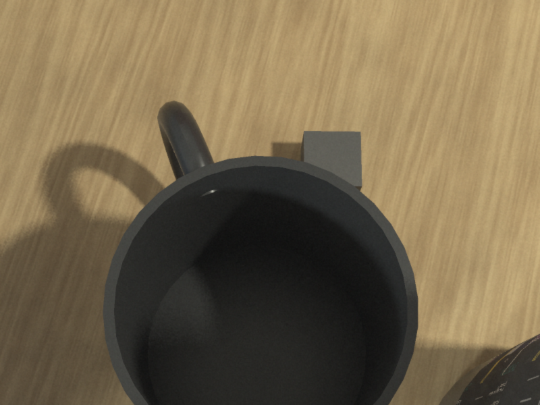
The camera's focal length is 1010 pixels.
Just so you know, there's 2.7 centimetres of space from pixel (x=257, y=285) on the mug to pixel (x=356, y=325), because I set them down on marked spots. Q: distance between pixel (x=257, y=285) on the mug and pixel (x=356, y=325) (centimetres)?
You said it's 2.7 centimetres.

